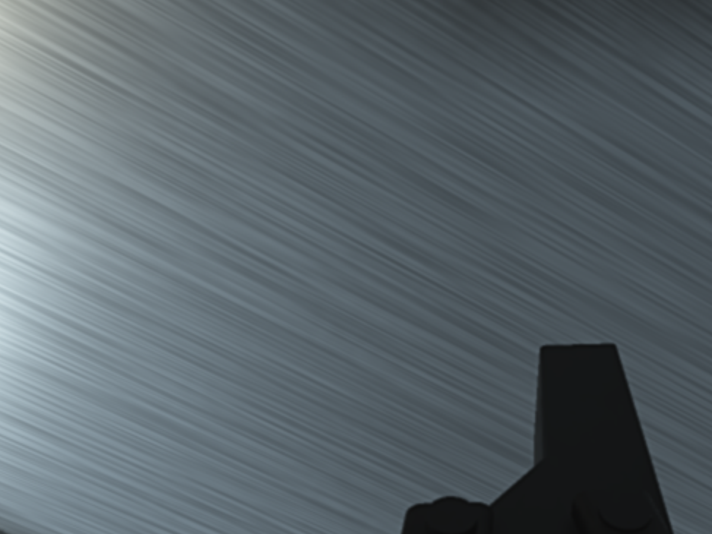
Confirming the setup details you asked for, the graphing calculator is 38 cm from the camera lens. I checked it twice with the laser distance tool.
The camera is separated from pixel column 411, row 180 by 18 cm.
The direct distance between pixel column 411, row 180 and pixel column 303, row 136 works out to 2 cm.
